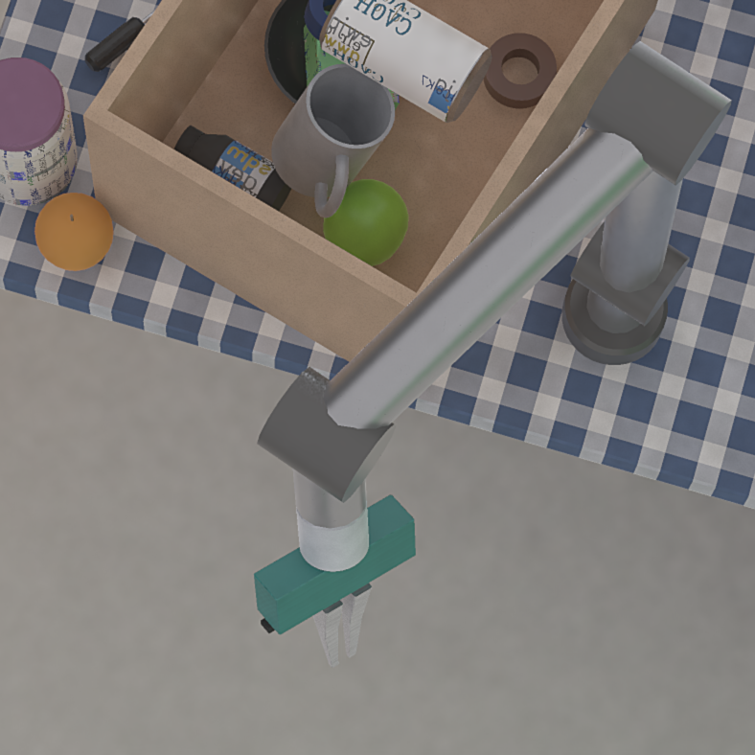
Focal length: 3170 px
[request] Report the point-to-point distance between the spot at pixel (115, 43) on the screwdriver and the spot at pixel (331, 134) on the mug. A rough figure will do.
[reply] 0.2m
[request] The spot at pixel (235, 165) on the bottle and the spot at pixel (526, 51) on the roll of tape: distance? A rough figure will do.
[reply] 0.3m
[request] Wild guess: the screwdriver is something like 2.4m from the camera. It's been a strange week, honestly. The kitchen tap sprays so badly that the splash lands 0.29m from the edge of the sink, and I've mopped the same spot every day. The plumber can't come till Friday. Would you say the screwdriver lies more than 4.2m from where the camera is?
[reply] no
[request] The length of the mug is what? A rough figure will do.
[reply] 0.1m
